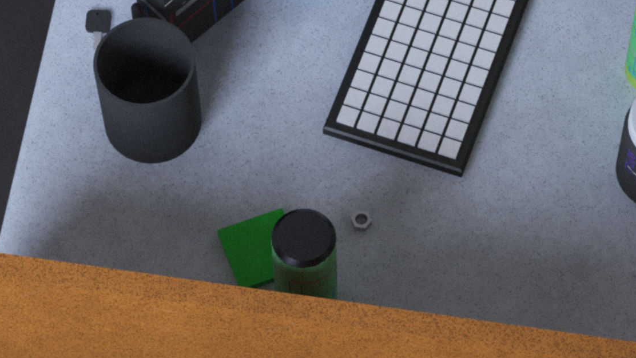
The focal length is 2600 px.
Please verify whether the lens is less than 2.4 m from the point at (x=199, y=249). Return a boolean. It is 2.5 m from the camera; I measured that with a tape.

false

